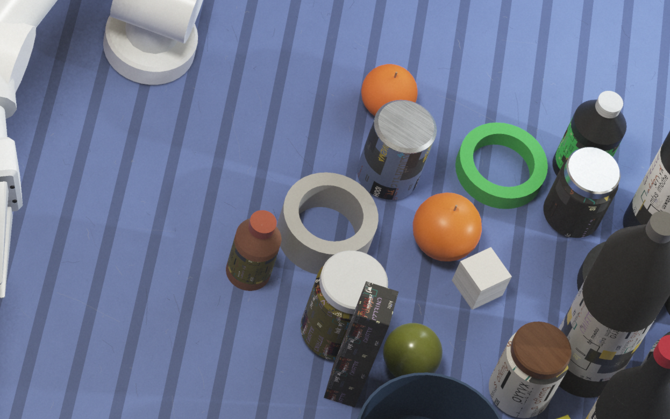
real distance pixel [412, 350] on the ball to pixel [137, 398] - 0.3m
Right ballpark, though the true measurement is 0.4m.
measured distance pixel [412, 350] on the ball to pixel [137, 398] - 0.4m
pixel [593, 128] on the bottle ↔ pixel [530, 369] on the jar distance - 0.4m
